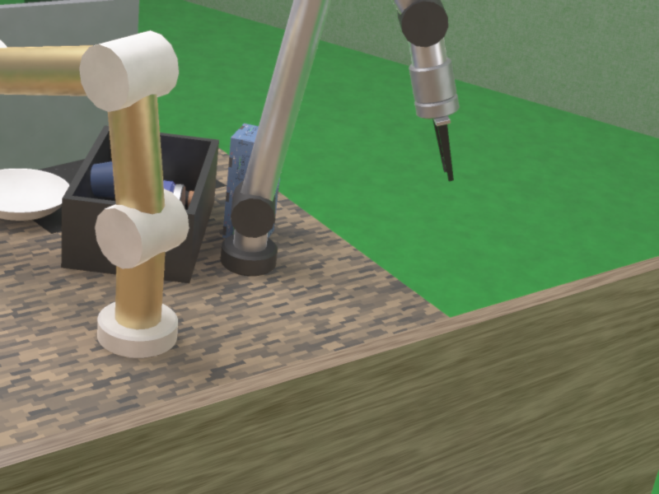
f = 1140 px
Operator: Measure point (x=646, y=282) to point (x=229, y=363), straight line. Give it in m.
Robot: About 0.598 m, straight-line.
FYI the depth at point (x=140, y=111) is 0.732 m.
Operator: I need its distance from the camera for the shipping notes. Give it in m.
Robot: Using the given value, 0.732 m.
